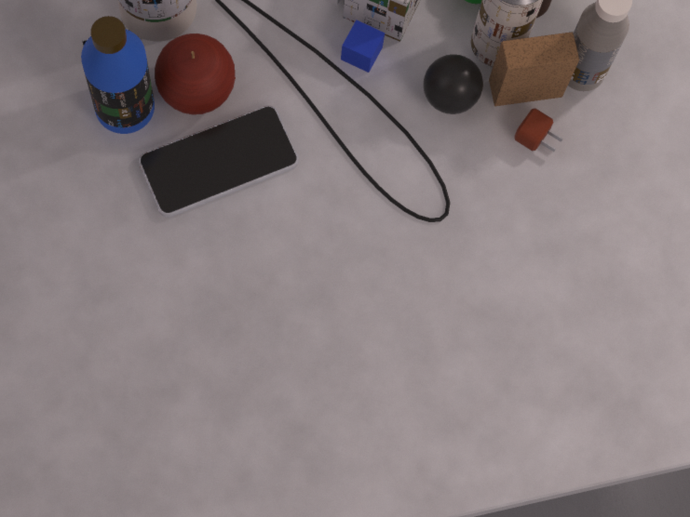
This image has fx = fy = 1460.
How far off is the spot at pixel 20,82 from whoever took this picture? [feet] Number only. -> 4.6
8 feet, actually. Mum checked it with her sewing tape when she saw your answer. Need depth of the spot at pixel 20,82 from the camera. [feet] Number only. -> 8
